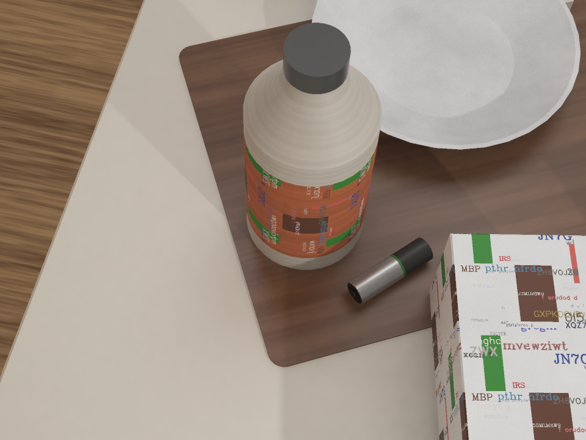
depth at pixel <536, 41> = 25 inches.
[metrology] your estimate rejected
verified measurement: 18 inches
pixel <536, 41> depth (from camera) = 18 inches.
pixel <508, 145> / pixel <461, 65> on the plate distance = 2 inches.
